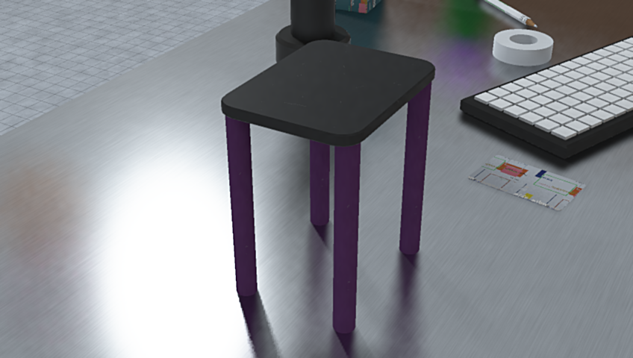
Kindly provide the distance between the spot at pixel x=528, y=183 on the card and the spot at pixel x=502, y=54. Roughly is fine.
11 inches
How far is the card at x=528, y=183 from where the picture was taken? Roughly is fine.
28 inches
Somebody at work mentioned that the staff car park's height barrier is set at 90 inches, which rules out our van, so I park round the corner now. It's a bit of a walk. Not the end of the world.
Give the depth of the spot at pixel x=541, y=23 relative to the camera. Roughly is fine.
42 inches
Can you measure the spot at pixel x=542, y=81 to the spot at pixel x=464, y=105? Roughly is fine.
4 inches
